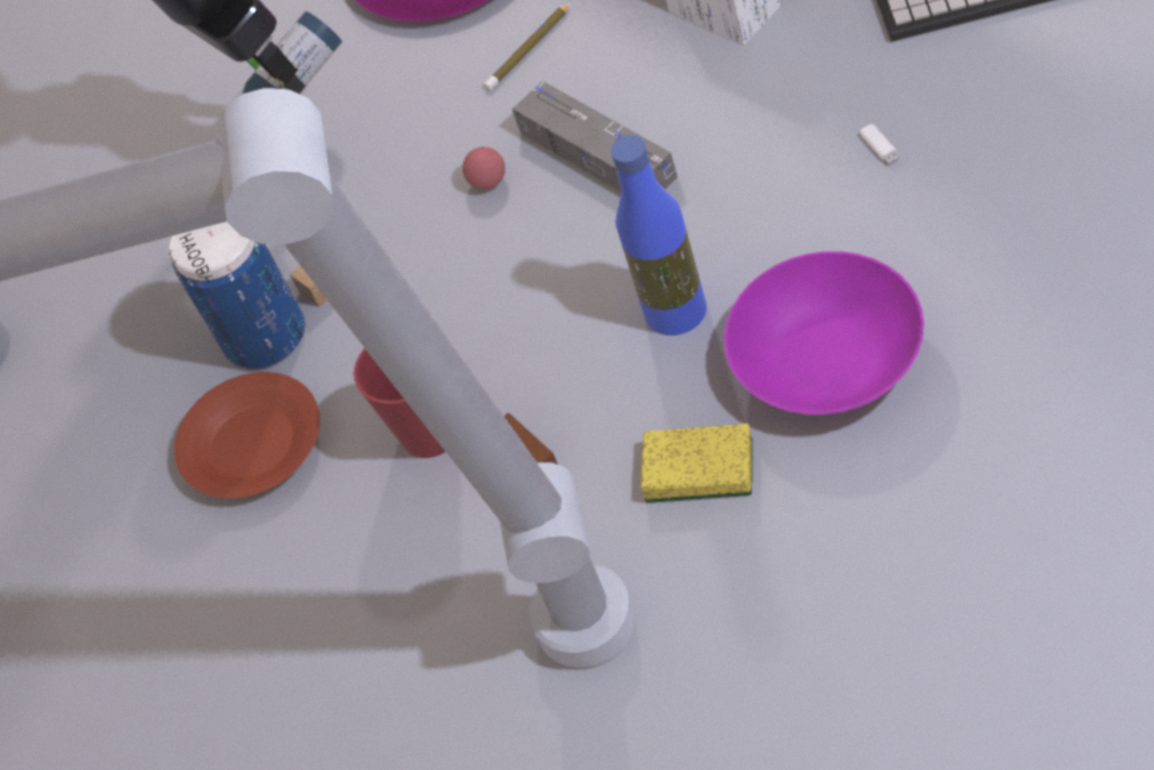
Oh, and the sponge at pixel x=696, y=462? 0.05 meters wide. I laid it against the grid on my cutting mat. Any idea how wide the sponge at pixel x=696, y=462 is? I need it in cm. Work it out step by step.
True size = 5.0 cm (as stated)
There's nothing to calculate: the width is 5.0 cm.
